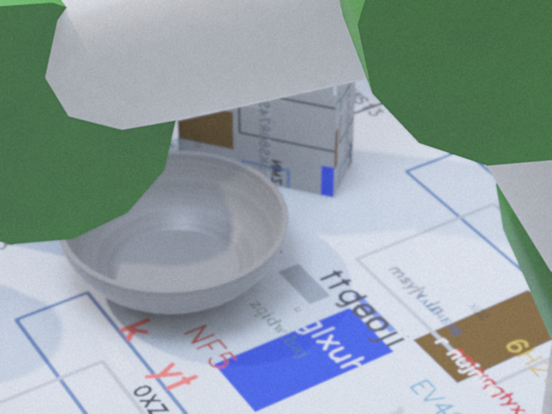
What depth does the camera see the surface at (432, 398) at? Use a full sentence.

Seen from the camera, the surface at (432, 398) lies at a depth of 0.743 m.

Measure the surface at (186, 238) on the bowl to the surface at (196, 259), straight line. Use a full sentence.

In the real scene, the surface at (186, 238) on the bowl and the surface at (196, 259) are separated by 0.019 m, point to point.

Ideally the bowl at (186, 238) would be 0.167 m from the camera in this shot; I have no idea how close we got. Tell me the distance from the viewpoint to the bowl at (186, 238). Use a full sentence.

The z-distance from the camera to the bowl at (186, 238) is 0.833 m.

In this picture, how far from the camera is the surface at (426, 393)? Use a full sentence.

The camera is separated from the surface at (426, 393) by 0.746 m.

